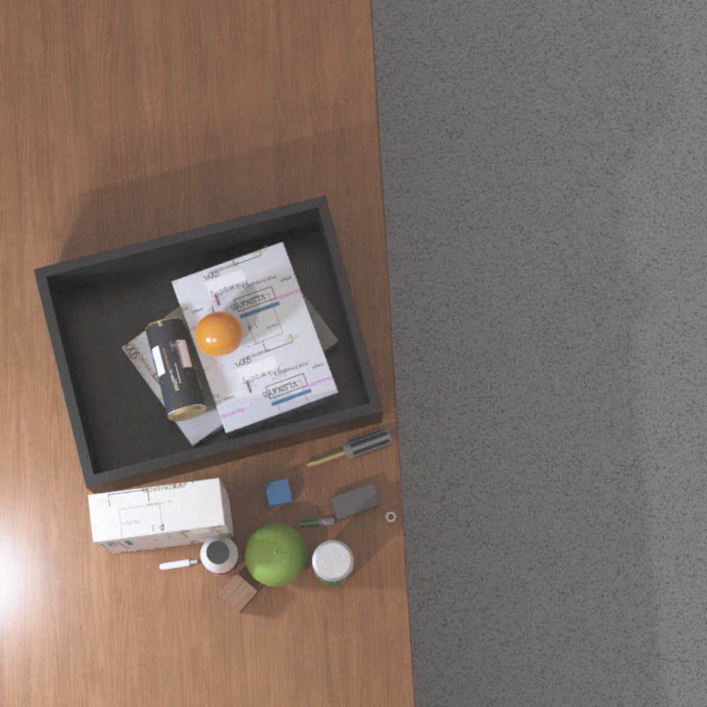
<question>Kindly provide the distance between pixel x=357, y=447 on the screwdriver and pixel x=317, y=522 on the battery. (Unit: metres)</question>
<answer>Approximately 0.11 m.</answer>
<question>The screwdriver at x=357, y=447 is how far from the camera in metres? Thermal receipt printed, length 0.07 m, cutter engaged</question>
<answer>Approximately 2.74 m.</answer>
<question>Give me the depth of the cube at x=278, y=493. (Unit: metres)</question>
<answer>Approximately 2.72 m.</answer>
